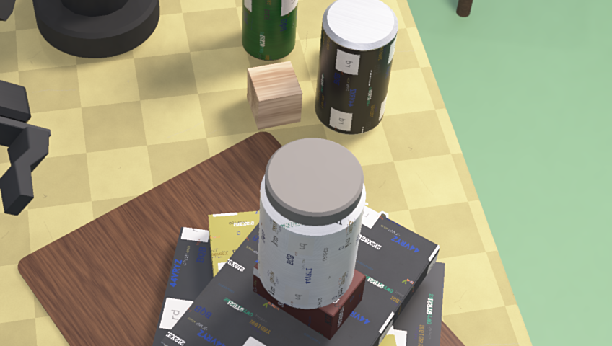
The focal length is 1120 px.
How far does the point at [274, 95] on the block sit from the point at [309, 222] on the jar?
~11.9 inches
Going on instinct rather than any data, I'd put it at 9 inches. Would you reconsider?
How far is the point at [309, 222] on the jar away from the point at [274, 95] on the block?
~11.9 inches
